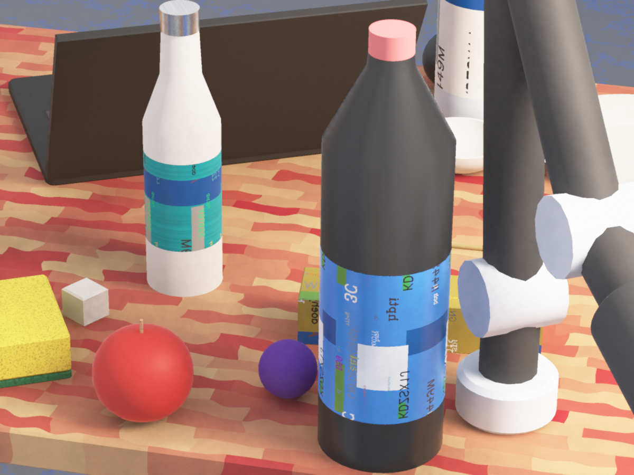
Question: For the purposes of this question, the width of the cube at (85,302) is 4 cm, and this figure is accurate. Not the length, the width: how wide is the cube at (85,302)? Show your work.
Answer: True size = 4.0 cm (given)
No estimate is needed, so the answer is 4.0 cm.
